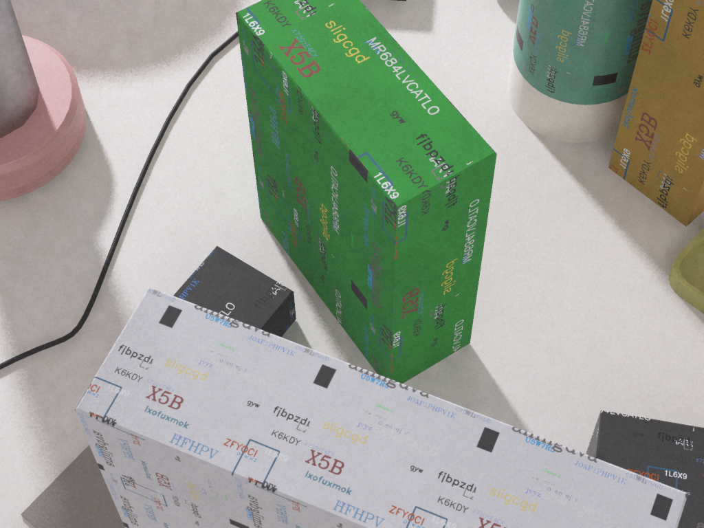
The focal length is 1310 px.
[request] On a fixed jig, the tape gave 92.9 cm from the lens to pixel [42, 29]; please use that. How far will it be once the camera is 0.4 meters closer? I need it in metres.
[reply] 0.529 meters
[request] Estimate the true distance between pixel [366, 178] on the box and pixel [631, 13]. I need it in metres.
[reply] 0.236 meters
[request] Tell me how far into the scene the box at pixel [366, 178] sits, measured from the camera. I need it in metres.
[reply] 0.629 meters
